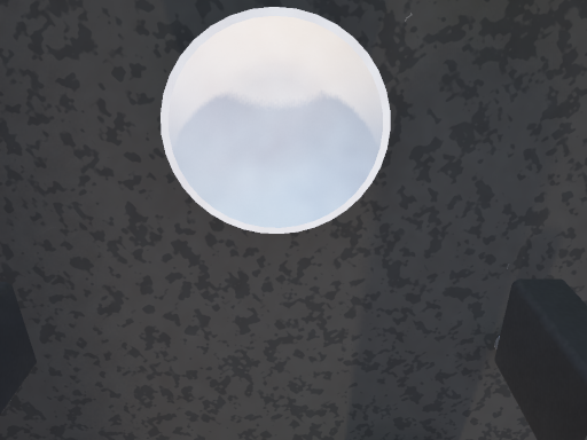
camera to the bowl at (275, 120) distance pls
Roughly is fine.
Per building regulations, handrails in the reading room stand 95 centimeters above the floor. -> approximately 21 centimeters
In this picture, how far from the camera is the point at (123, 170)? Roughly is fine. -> approximately 22 centimeters
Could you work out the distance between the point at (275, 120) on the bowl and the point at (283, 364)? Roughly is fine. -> approximately 14 centimeters
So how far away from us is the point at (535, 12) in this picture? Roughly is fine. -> approximately 20 centimeters
